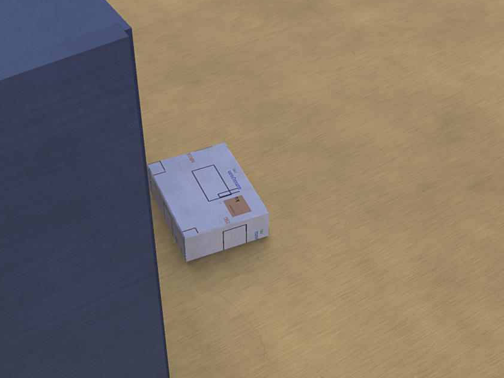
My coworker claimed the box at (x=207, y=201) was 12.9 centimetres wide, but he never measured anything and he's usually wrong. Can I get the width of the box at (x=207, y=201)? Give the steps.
Depth ≈ 54.3 cm
Endpoints: (162, 214), (252, 186)
Apparent span = sqrt((252 - 162)^2 + (214 - 186)^2) = 94 px
Focal length ≈ 860 px
Physical span = depth * apparent span / focal length = 54.3 * 94 / 860 = 5.9 cm
